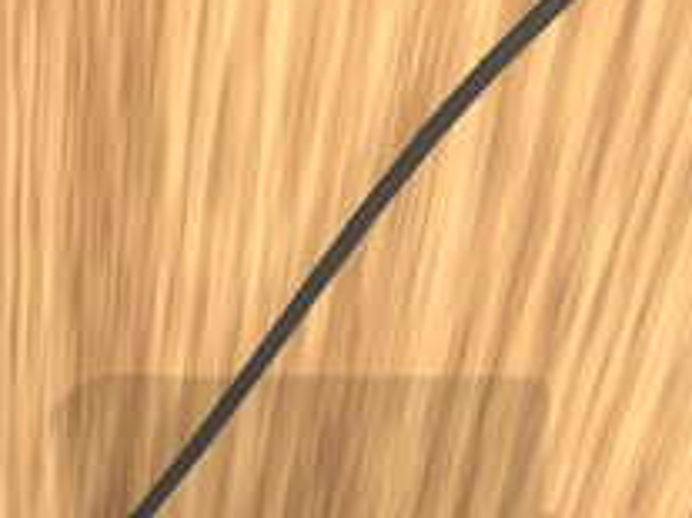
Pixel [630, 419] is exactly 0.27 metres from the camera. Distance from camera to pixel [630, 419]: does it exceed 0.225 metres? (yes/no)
Yes
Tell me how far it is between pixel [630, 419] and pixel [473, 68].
Straight line: 0.104 metres.
